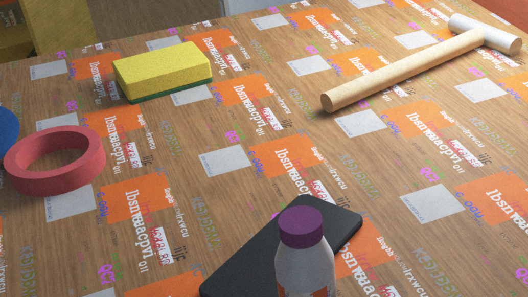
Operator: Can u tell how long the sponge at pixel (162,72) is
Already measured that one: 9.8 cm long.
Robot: 9.8 cm
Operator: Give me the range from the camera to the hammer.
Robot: 71.6 cm
